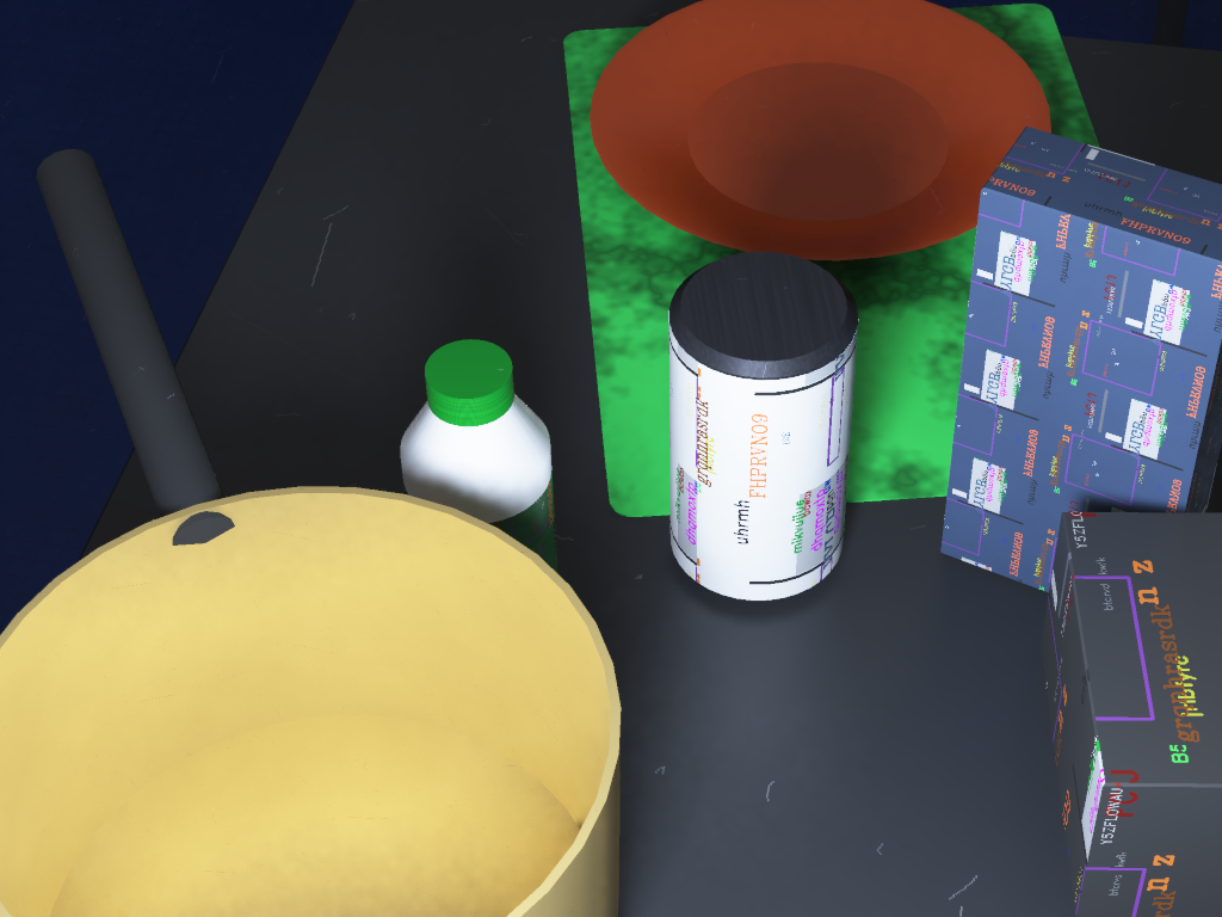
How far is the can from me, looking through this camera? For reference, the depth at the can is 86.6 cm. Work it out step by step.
Distance from the camera = 86.6 cm (your figure)
No estimate is needed, so the answer is 86.6 cm.
